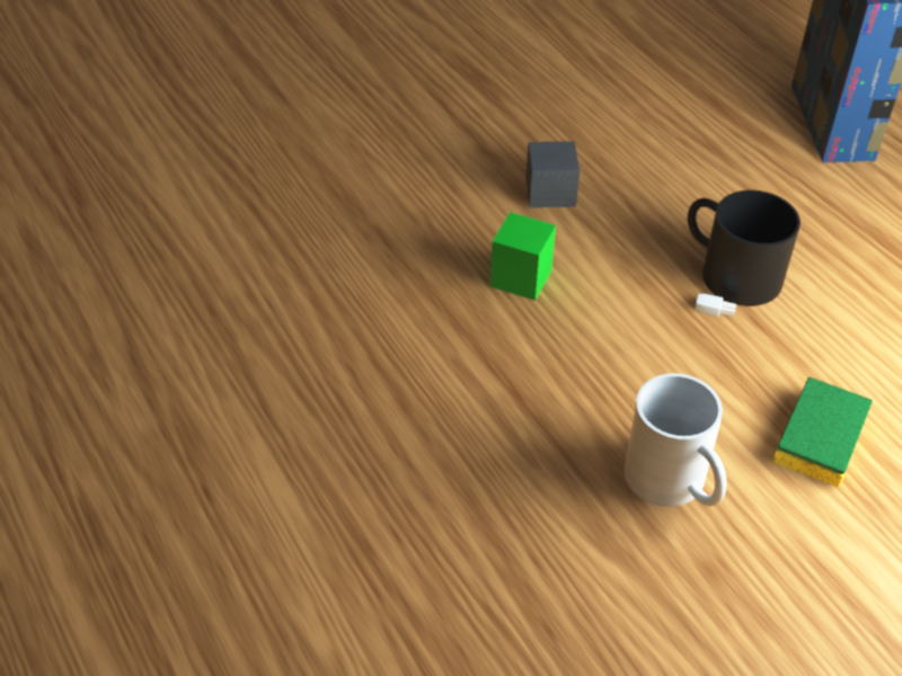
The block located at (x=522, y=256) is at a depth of 1.299 m.
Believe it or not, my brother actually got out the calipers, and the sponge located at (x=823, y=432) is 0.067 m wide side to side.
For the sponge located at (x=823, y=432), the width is 0.067 m.
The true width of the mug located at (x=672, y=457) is 0.079 m.
